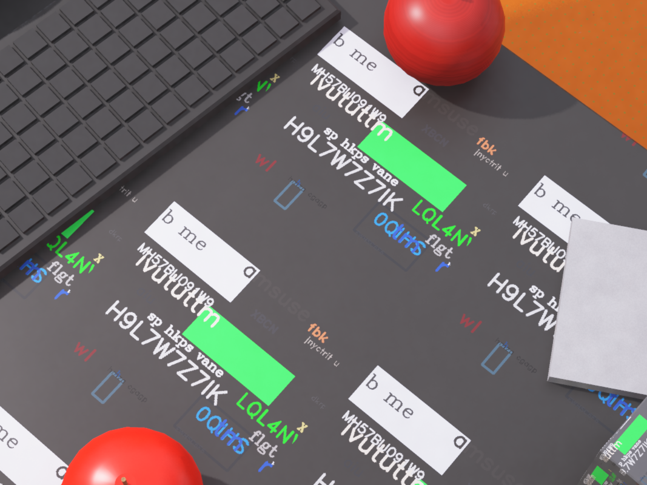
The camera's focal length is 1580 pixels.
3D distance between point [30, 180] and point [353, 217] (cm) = 20
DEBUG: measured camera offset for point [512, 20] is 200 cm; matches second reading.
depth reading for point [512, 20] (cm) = 200
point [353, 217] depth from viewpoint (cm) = 94
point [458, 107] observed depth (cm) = 97
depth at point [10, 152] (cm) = 93
